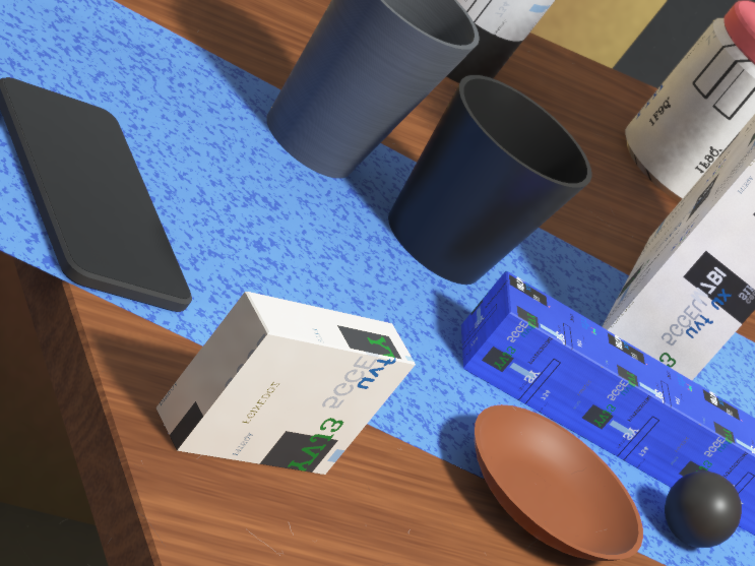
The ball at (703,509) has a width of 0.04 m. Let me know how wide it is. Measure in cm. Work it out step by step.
Physical span = 4.0 cm (as stated)
Answer: 4.0 cm
